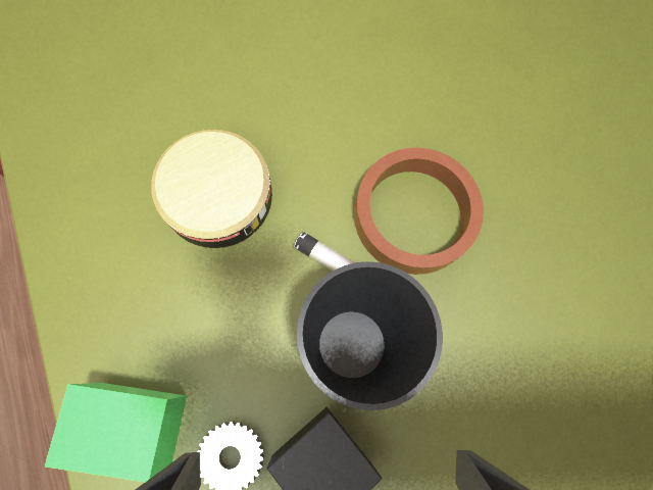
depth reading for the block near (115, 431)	0.28 meters.
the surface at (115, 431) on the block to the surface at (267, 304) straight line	0.13 meters.
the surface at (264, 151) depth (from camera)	0.38 meters.
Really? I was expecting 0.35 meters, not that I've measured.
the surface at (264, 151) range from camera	0.38 meters.
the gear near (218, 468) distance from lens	0.31 meters.
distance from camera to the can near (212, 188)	0.33 meters.
